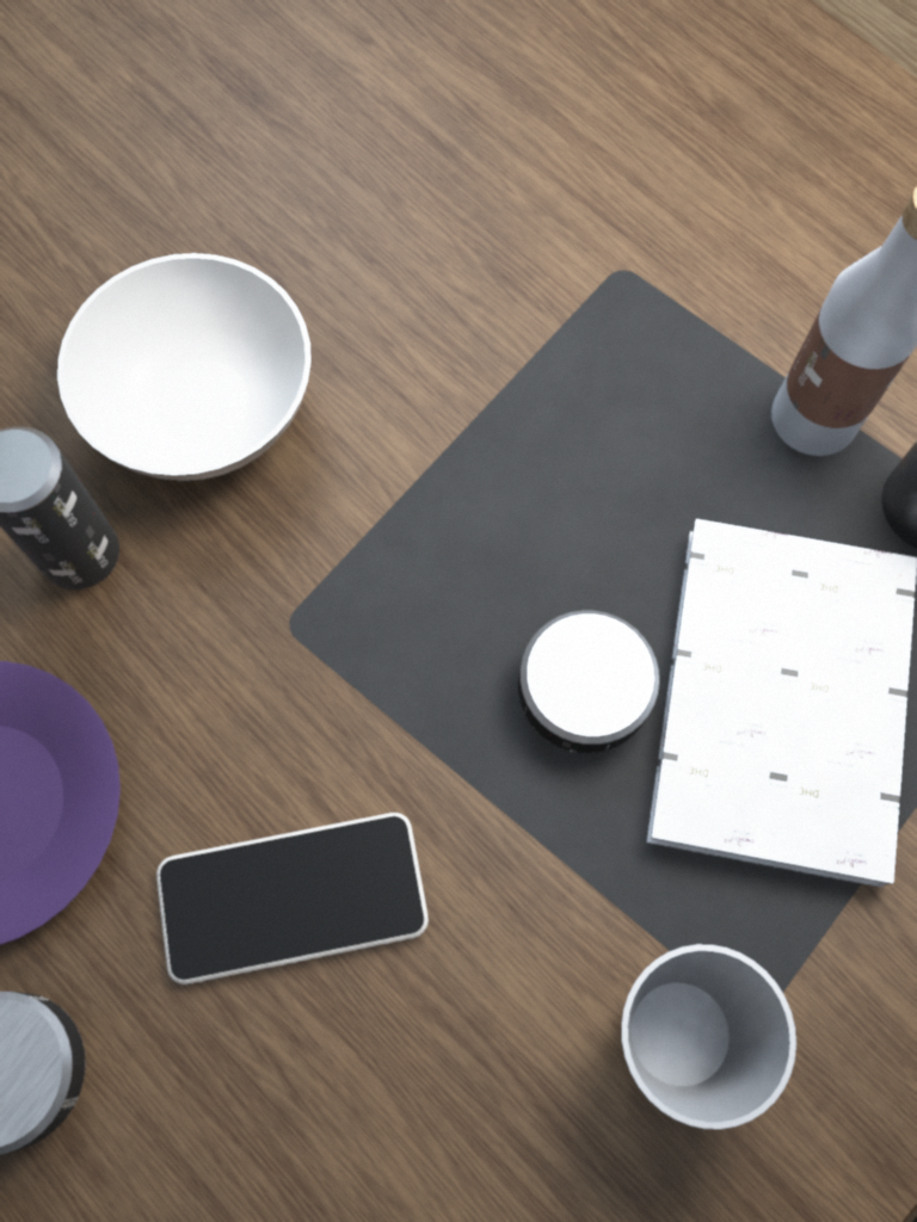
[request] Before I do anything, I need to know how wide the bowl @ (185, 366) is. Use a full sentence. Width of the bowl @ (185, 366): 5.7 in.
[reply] The span of the bowl @ (185, 366) from edge to edge is 5.7 in.
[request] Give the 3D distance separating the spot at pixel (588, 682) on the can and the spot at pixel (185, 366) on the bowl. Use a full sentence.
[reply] The direct distance between the spot at pixel (588, 682) on the can and the spot at pixel (185, 366) on the bowl works out to 12.8 in.
